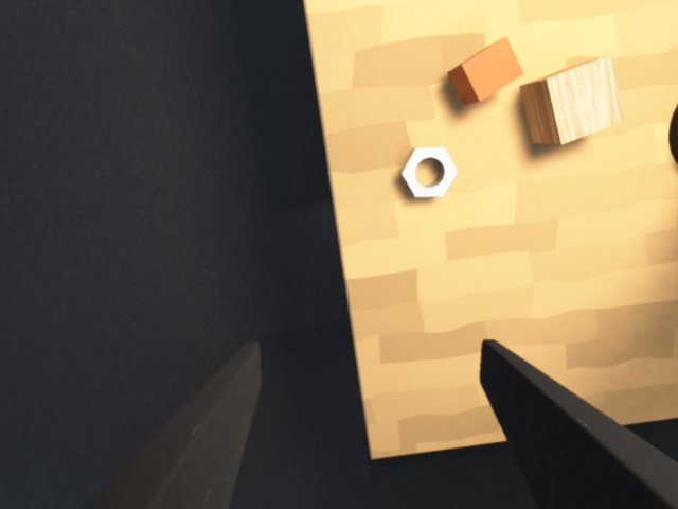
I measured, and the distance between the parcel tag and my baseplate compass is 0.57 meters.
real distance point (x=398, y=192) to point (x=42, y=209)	1.14 meters.
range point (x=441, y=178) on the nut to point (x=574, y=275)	0.16 meters.
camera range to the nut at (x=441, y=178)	0.36 meters.
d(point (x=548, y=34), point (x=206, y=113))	0.92 meters.
